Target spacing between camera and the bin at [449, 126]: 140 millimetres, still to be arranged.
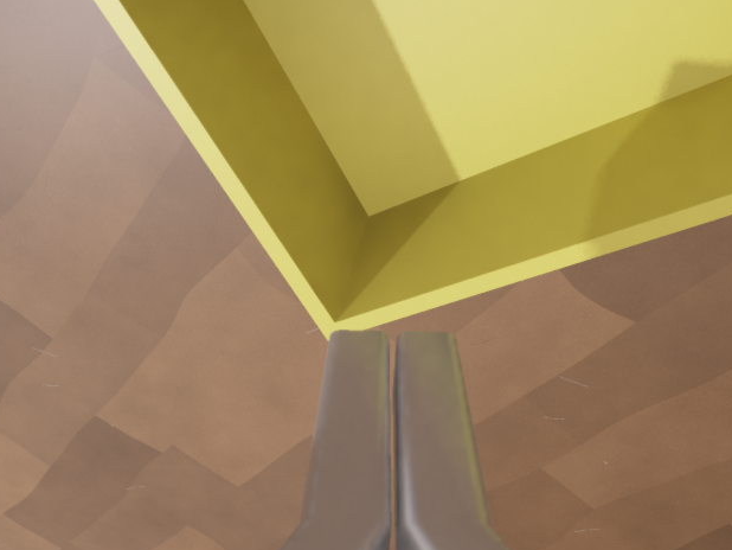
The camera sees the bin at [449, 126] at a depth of 187 millimetres.
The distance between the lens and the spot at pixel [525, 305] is 222 millimetres.
